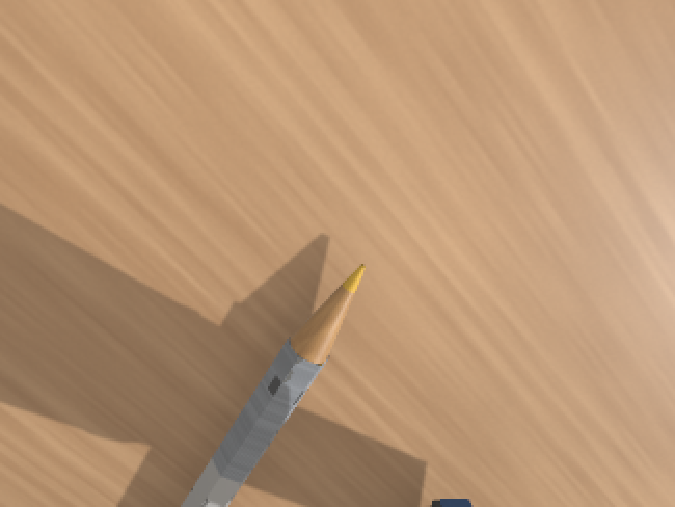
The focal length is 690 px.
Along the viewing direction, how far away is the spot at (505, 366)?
0.13 meters
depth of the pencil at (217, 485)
0.128 meters
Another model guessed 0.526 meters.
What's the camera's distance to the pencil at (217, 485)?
0.128 meters
